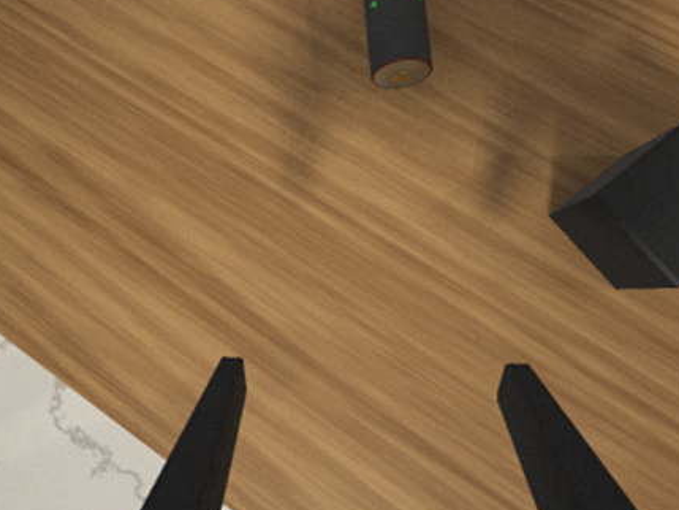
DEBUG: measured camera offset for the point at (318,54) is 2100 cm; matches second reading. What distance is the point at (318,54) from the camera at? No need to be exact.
Roughly 17 cm. The 2100 cm figure must have the wrong number or unit.
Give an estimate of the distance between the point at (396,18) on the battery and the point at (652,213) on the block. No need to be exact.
10 cm.
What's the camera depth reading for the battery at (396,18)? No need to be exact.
14 cm.
